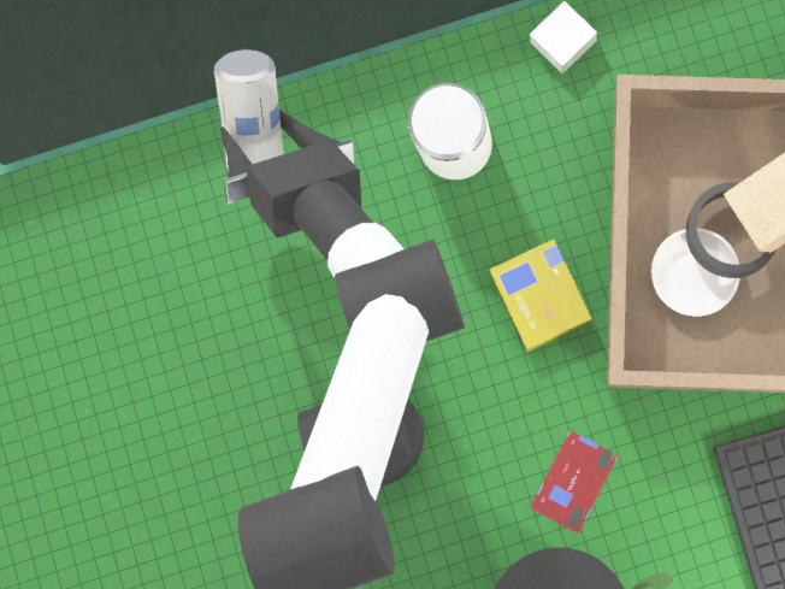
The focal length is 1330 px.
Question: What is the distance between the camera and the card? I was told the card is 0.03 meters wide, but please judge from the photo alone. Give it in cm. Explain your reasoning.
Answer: Real size: about 5.2 cm
Endpoints: (550, 469), (598, 494)
Size in the image = sqrt((598 - 550)^2 + (494 - 469)^2) = 54 px
Distance from the camera = focal length * real size / size in the image = 1330 * 5.2 / 54 = 128.1 cm
